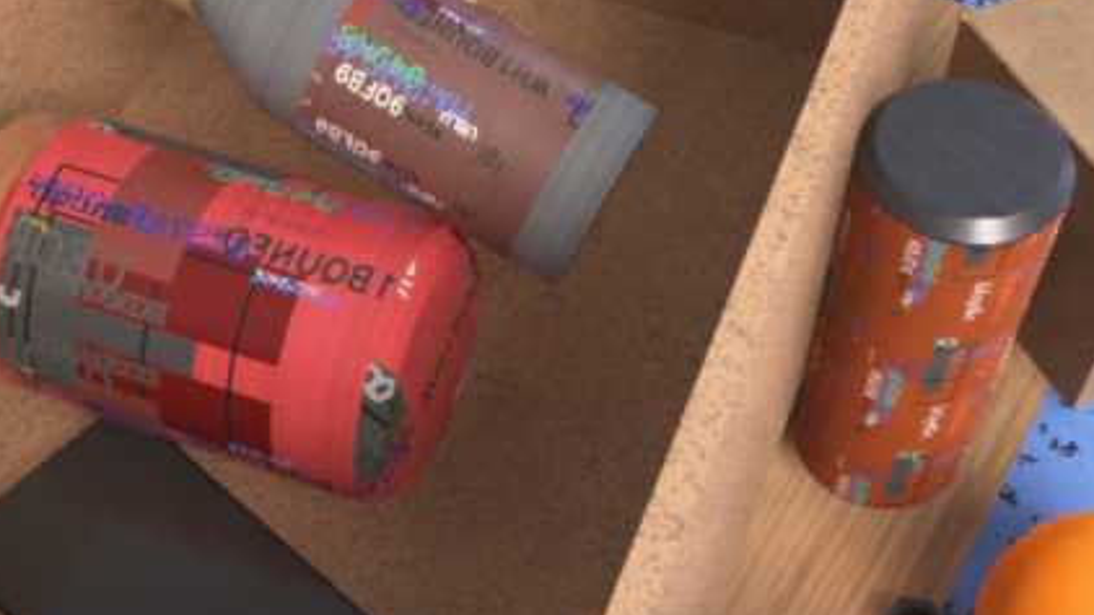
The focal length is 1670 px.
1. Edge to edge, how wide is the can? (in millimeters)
50mm
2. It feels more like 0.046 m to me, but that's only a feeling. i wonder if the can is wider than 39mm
yes
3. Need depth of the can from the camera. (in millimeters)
407mm
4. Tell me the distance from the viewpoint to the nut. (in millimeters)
477mm
